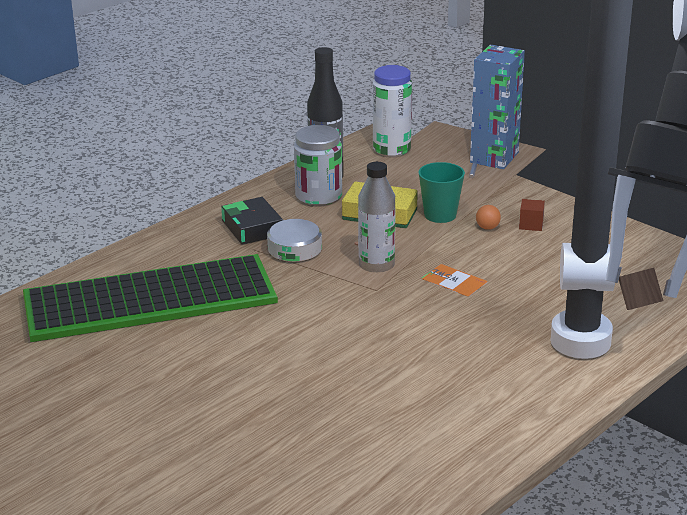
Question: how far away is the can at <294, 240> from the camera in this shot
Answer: 2.06 m

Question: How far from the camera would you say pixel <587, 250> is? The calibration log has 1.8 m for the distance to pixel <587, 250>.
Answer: 1.8 m

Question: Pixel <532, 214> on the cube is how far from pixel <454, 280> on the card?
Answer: 0.21 m

